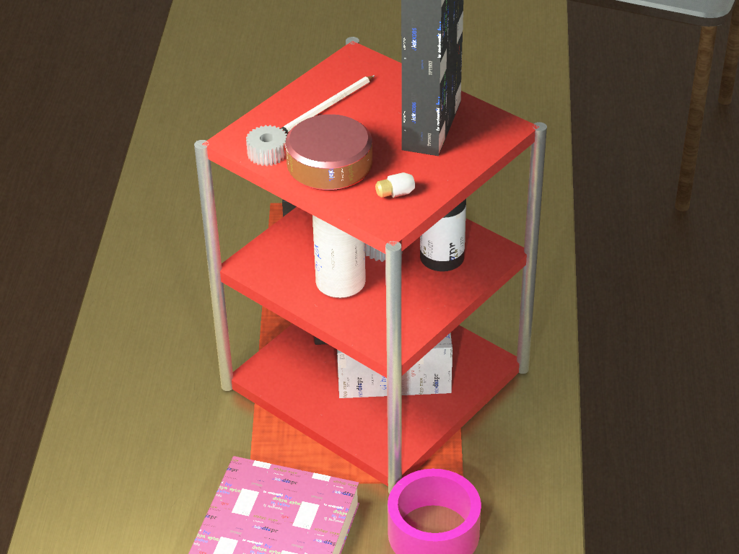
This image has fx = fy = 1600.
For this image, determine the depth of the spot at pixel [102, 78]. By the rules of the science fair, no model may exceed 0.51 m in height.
3.54 m
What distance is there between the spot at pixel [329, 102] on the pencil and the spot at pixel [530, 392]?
0.43 m
